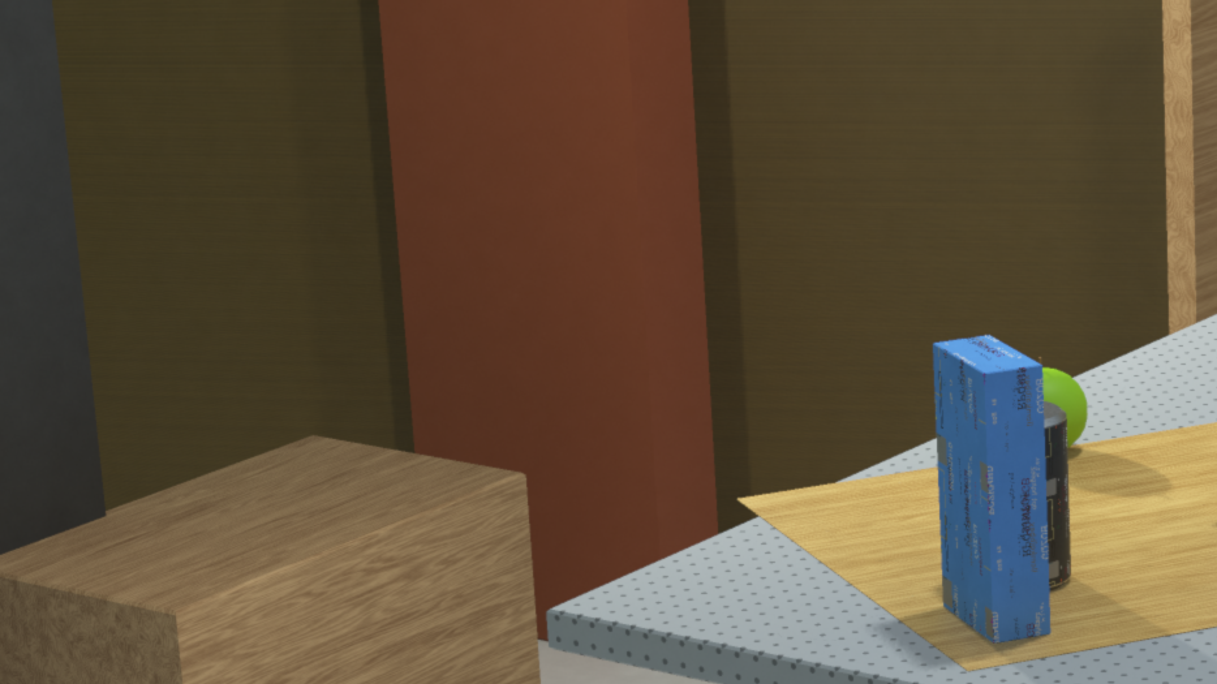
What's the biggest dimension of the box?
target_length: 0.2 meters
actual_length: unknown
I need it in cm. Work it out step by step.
Depth: about 269.4 cm
Endpoints: (986, 335), (998, 642)
Size in pixels = sqrt((998 - 986)^2 + (642 - 335)^2) = 307 px
Focal length: about 4080 px
True size = depth * size in pixels / focal length = 269.4 * 307 / 4080 = 20.3 cm
